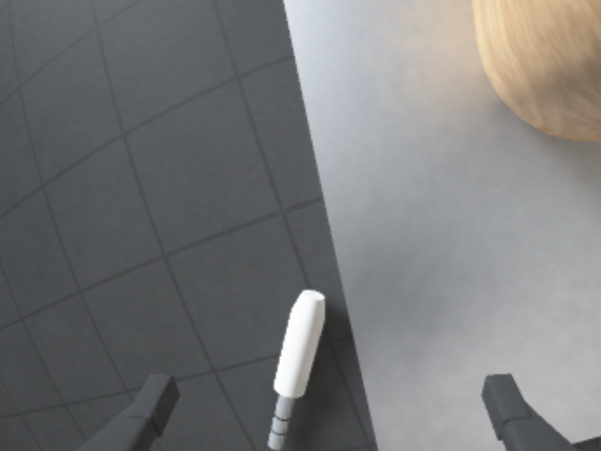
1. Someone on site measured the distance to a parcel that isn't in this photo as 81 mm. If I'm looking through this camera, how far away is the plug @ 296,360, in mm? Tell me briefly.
The plug @ 296,360 sits about 135 mm away.
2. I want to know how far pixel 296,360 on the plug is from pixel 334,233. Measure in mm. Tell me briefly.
Looks like 45 mm.
